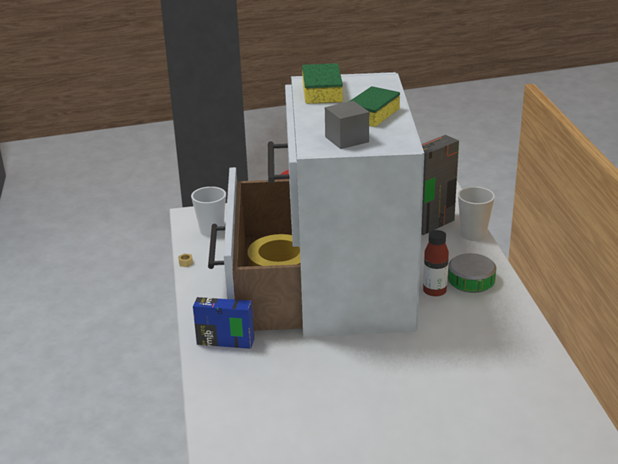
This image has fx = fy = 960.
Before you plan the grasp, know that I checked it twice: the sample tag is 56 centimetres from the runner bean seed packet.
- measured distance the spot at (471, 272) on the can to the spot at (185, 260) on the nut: 53 centimetres
